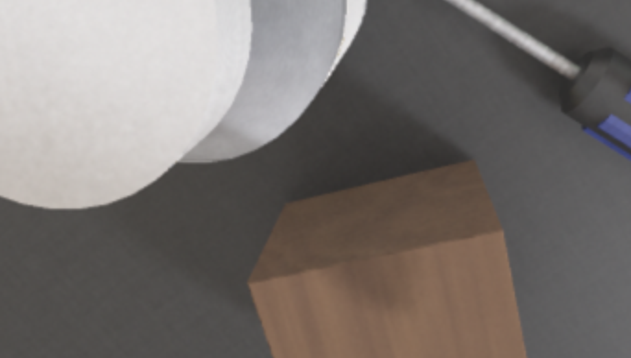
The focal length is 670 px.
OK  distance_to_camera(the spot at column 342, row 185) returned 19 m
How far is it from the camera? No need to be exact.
19 m can't be right. It looks like about 19 cm.

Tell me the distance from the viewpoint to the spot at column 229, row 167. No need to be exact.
19 cm

